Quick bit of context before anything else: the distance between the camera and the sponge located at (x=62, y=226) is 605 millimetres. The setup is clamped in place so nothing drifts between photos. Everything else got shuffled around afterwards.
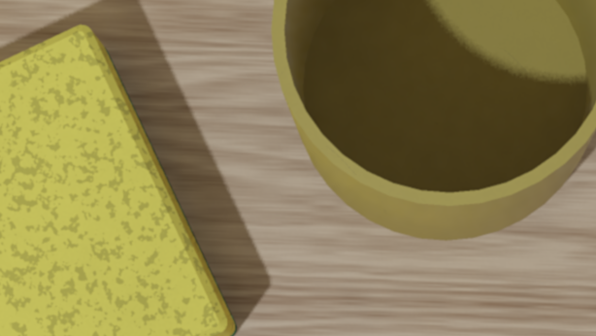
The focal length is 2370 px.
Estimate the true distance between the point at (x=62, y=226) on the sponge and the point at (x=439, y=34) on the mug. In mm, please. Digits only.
114
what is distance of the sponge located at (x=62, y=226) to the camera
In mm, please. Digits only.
605
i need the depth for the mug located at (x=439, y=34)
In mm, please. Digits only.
637
